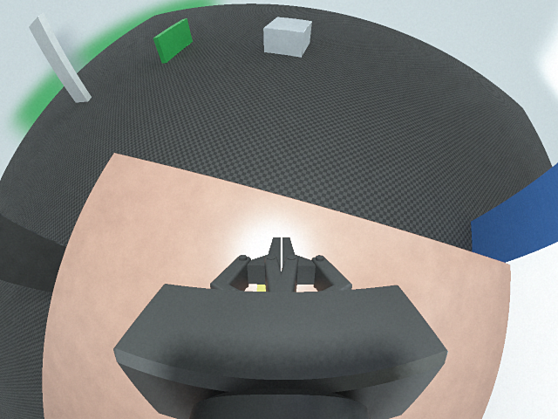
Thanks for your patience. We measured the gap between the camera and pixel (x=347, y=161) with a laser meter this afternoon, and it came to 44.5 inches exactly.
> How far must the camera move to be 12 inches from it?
It works out to 32.5 inches.
